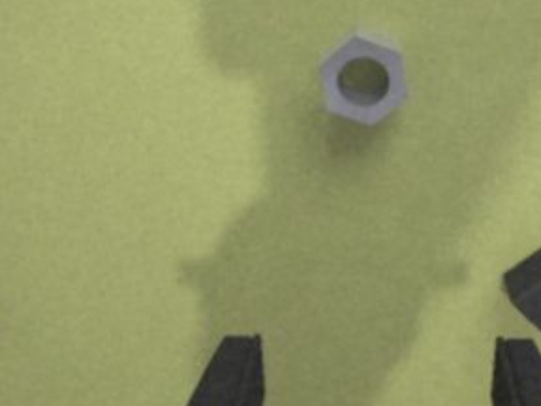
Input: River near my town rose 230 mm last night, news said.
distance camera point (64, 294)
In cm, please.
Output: 35.3 cm
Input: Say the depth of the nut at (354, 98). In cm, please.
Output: 27.3 cm
